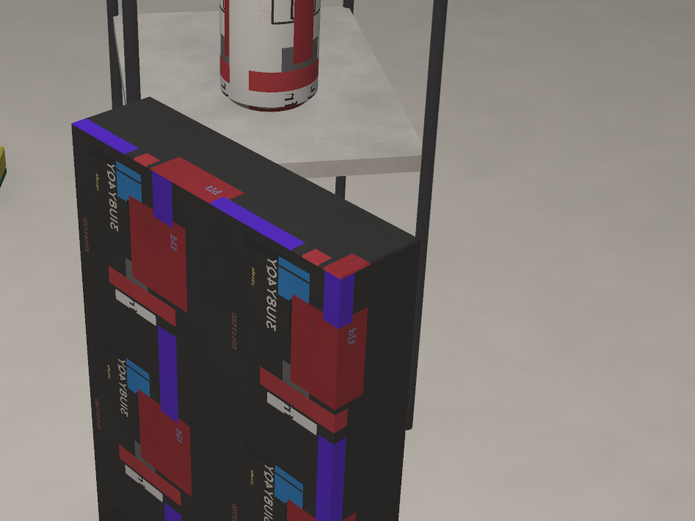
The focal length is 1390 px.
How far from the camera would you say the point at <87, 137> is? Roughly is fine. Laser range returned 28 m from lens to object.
It looks closer to 28 in, so I'd double-check that 28 m.
